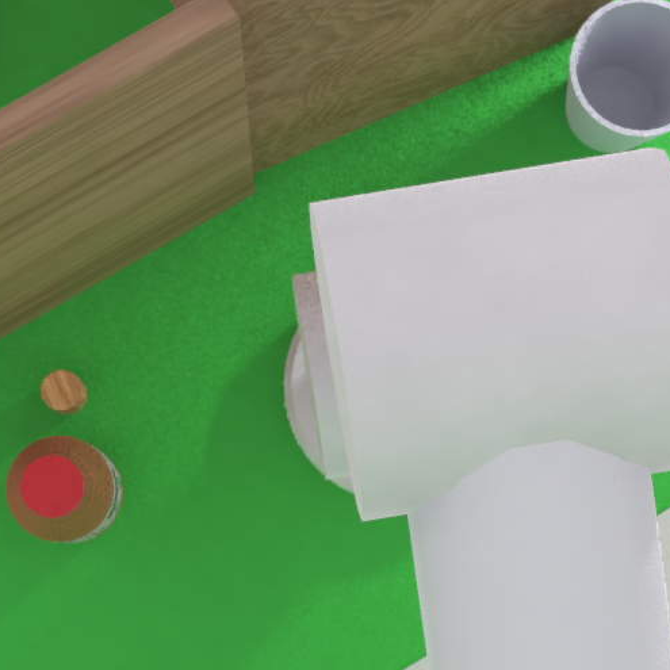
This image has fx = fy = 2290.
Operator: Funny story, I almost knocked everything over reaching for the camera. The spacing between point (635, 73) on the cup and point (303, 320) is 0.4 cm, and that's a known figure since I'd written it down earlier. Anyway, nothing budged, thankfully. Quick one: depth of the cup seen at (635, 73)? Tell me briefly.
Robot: Approximately 123.5 cm.
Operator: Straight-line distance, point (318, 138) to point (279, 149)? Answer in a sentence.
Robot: That's roughly 2.9 cm.
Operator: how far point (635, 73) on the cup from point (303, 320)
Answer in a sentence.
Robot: That 0.4 cm doesn't fit this picture. I'd estimate 32.1 cm.
